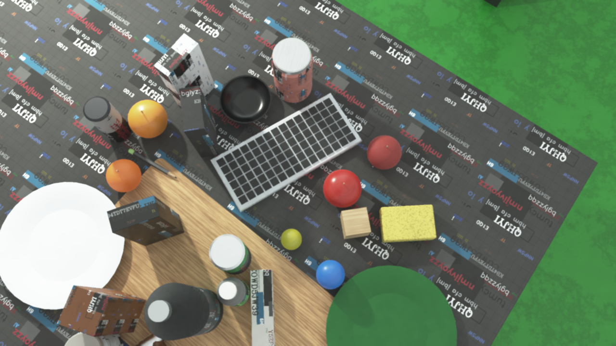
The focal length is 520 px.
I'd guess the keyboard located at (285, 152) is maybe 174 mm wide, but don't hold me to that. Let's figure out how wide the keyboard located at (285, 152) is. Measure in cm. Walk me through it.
Depth ≈ 110.5 cm
Edge pixels: (272, 126), (301, 176)
Span in pixels = √((301 - 272)² + (176 - 126)²) = 58 px
Real span = depth · span in pixels / focal length = 110.5 · 58 / 520 = 12.3 cm
